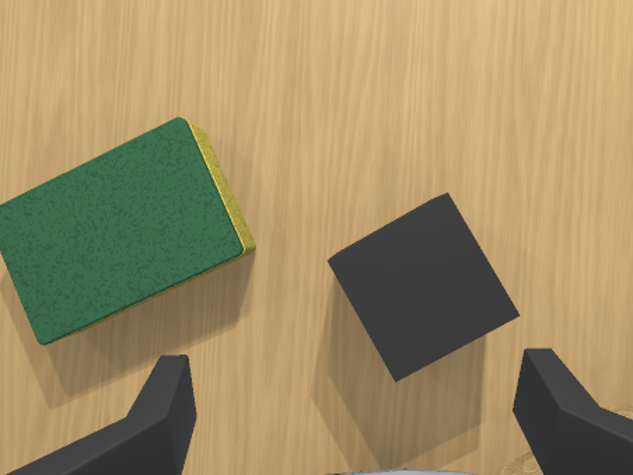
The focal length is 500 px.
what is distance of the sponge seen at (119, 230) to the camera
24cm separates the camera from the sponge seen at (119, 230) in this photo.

24cm

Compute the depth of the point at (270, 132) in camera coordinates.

26.3cm

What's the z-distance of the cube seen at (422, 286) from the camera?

20.1cm

